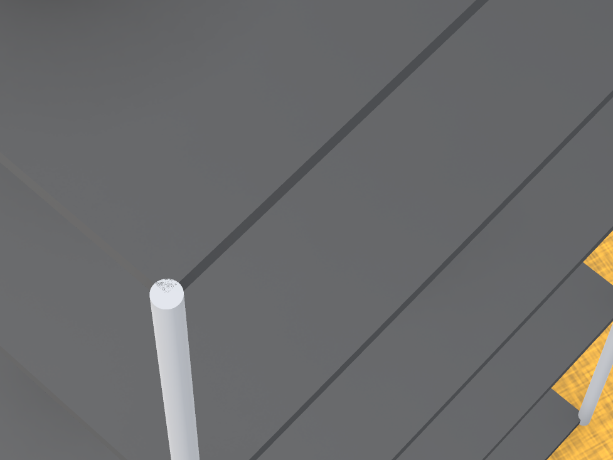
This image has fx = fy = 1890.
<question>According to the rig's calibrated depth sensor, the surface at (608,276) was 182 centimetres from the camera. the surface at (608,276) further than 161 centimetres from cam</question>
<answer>yes</answer>
